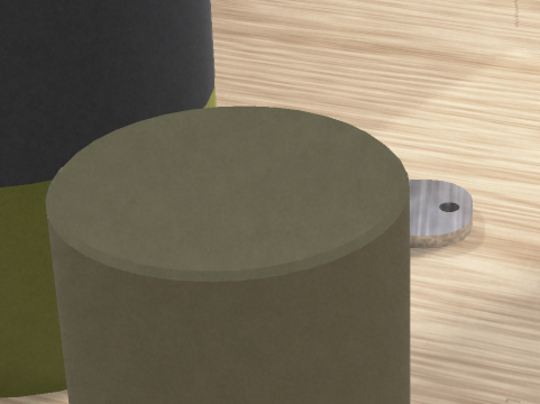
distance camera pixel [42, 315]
About 287 millimeters.
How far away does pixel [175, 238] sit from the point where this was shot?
About 167 millimeters from the camera.
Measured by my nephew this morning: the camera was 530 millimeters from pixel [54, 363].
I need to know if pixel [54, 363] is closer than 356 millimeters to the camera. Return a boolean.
false
